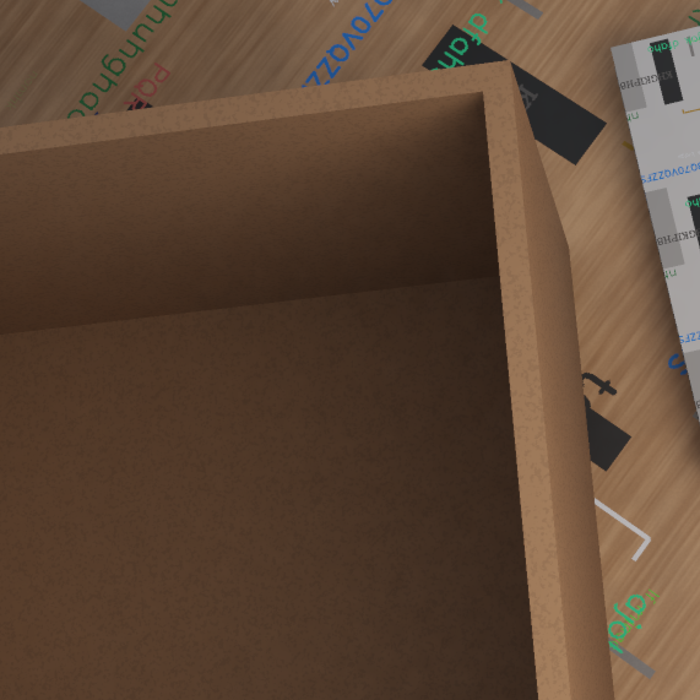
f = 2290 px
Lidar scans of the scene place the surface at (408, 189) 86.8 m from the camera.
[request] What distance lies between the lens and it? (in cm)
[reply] Roughly 86.8 cm. The 86.8 m figure must have the wrong number or unit.
